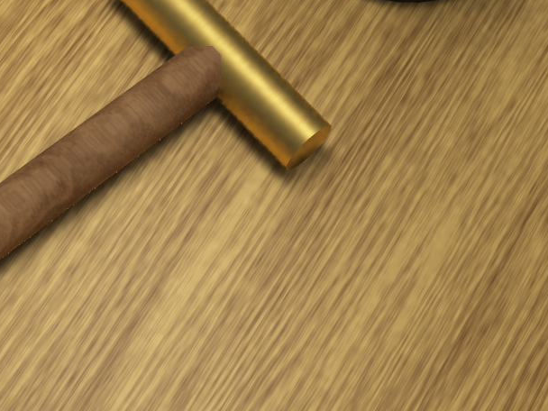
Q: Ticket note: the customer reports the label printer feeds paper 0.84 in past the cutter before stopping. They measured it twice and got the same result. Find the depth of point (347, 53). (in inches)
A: 37 in from the camera.
